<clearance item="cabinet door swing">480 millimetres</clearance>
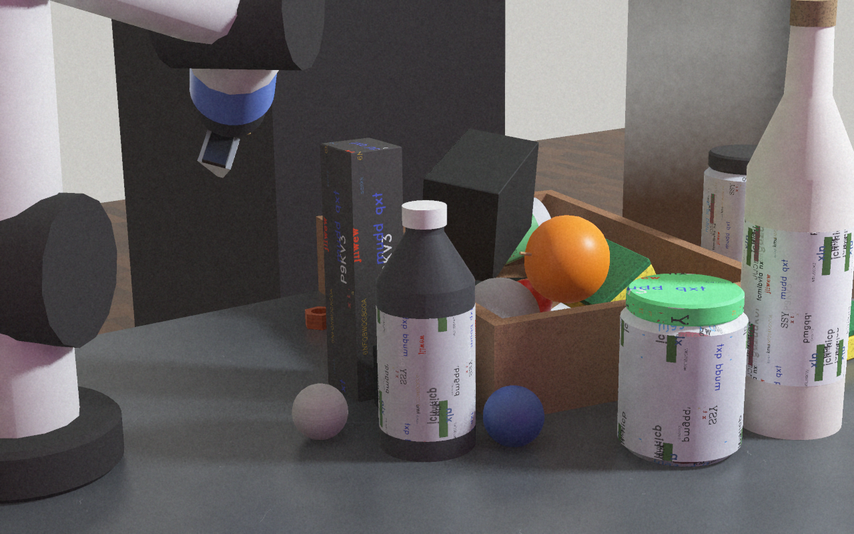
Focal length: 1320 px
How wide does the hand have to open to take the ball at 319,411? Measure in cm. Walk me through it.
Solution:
Depth ≈ 92.3 cm
Endpoints: (291, 411), (347, 411)
Span in pixels = 347 - 291 = 56 px
Real span = depth · span in pixels / focal length = 92.3 · 56 / 1320 = 3.9 cm
